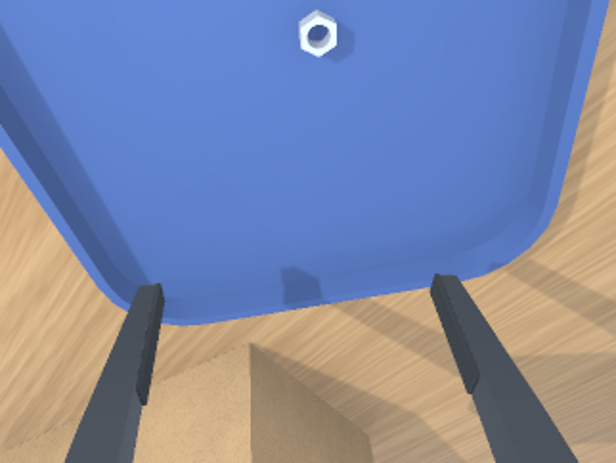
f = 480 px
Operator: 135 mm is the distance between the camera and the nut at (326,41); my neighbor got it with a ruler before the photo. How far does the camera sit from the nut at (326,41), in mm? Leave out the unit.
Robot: 135
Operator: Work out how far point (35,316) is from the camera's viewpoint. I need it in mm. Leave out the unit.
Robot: 208
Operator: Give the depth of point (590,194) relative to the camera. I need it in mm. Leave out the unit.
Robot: 193
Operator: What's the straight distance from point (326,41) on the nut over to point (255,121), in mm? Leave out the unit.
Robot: 33
